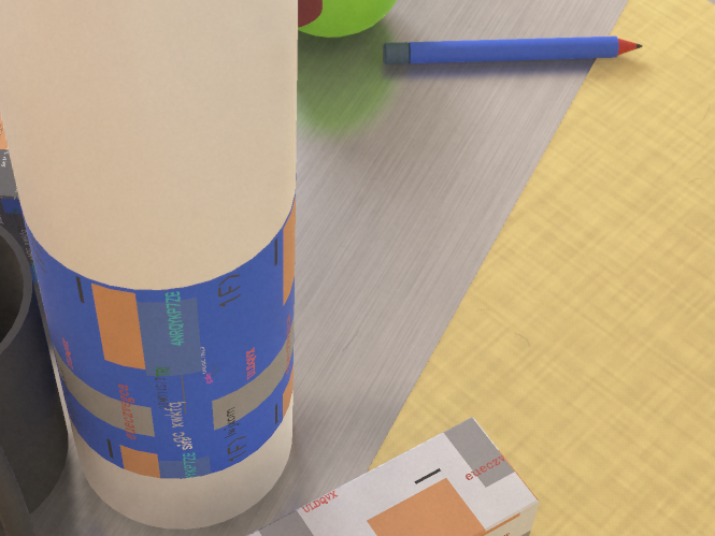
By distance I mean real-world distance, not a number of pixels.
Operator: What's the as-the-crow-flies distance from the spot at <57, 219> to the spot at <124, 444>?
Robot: 11.9 cm
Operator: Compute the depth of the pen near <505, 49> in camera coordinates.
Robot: 70.7 cm
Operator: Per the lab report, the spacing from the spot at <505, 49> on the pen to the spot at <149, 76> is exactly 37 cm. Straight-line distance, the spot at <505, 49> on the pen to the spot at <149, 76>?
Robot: 37 cm
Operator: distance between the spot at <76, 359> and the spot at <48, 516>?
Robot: 10.3 cm
